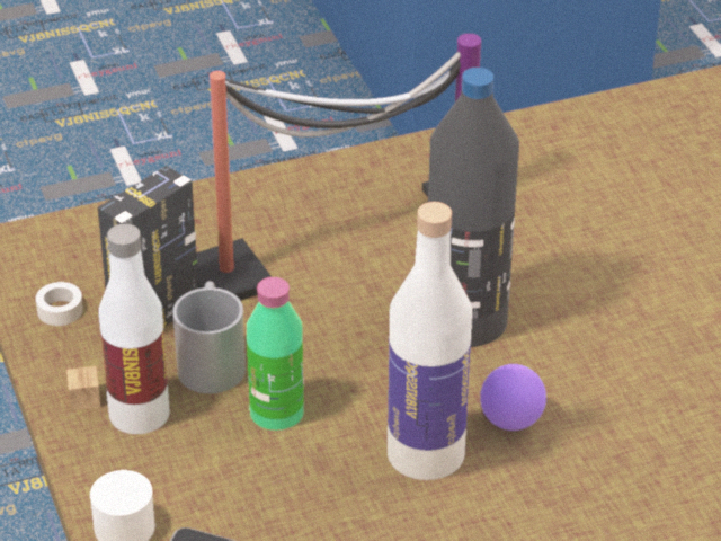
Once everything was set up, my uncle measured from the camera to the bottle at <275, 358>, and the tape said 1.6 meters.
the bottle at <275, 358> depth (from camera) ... 1.6 meters.
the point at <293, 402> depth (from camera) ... 1.64 meters.
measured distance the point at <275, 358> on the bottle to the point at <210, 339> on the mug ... 0.07 meters.
